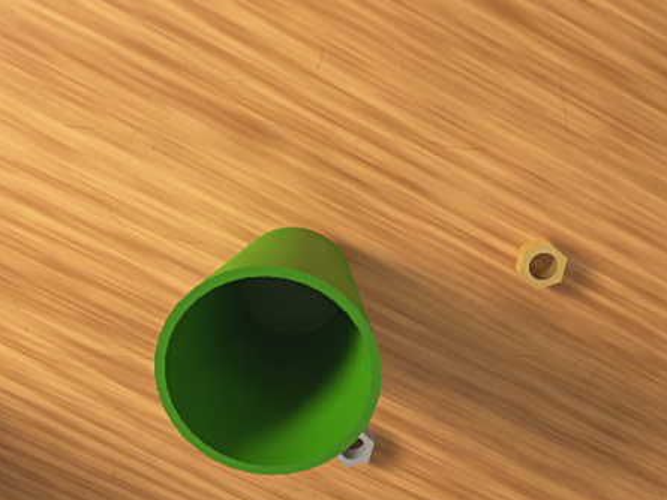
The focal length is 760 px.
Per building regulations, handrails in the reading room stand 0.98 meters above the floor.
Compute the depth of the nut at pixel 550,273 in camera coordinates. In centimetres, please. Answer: About 29 cm from the camera.
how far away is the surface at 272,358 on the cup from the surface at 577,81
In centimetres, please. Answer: Somewhere around 15 cm.
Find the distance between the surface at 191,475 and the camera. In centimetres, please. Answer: 32.5 cm.
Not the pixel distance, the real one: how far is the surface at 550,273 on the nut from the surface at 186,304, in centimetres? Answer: Straight line: 14.6 cm.
